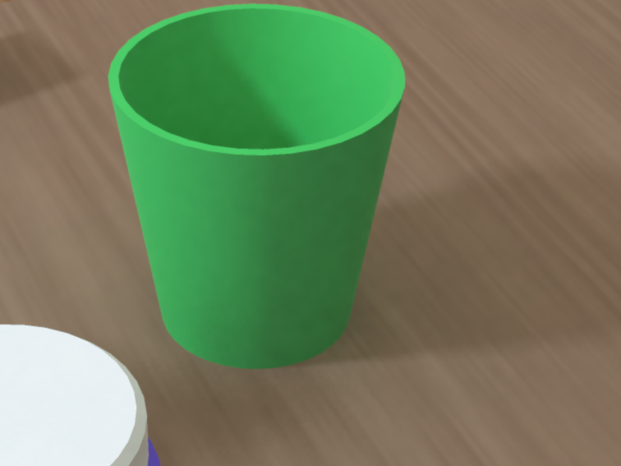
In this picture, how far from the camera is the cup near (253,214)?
49.9 centimeters
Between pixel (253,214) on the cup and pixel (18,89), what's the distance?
21 centimeters
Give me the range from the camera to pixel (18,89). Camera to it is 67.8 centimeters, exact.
67.8 centimeters
